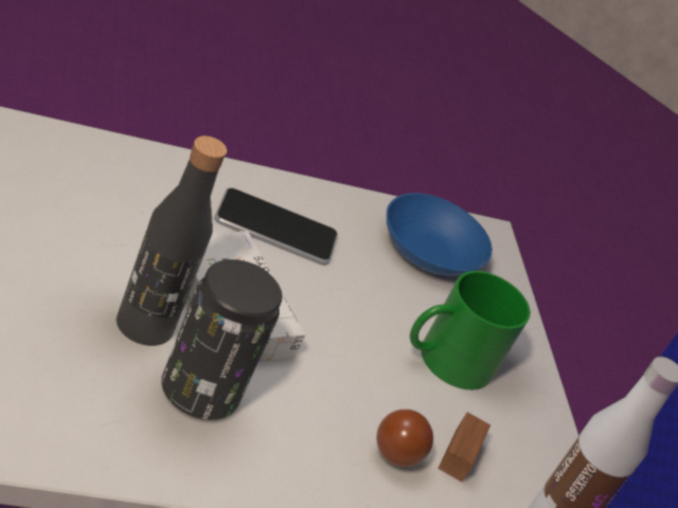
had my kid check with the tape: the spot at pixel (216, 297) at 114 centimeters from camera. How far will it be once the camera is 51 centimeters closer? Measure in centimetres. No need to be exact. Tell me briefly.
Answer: That would be 63 centimeters.
